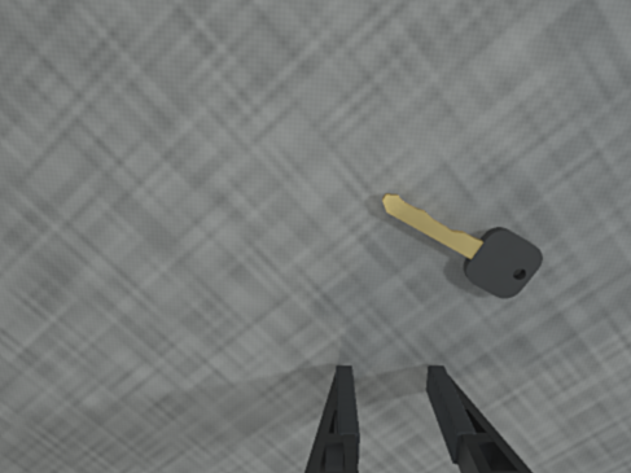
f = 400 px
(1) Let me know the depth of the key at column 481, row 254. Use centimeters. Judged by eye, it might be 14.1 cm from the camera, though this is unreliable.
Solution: roughly 12 cm
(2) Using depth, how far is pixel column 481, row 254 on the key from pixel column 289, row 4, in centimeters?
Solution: roughly 9 cm
